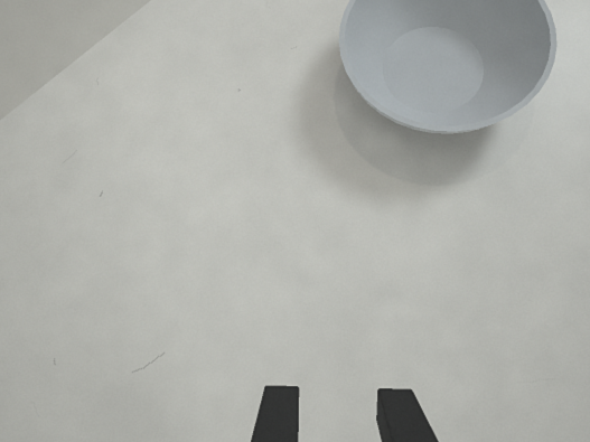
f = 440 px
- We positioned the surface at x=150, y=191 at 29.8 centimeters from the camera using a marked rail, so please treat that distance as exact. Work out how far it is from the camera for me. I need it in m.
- 0.298 m
